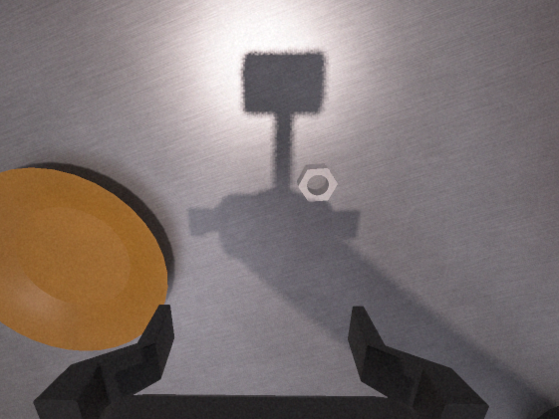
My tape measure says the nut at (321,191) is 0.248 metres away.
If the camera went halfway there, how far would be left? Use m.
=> 0.124 metres.
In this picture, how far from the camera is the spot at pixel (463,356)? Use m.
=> 0.332 metres.
